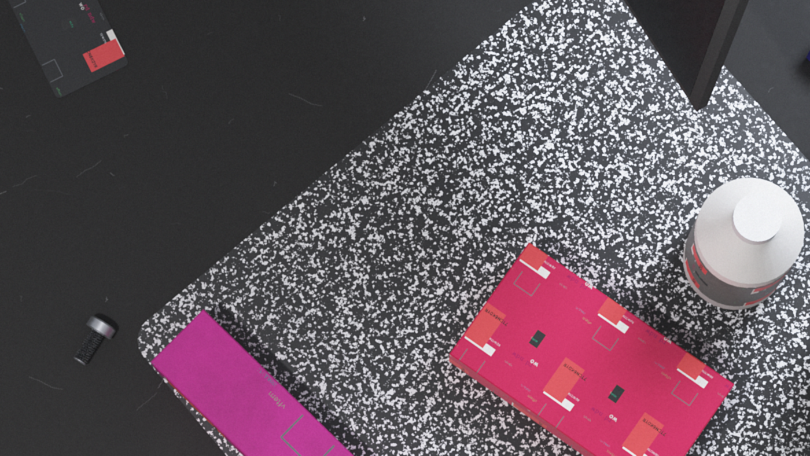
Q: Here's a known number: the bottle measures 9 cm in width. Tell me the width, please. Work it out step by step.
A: Actual span ≈ 9.0 cm (your figure)
No estimate is needed, so the answer is 9.0 cm.
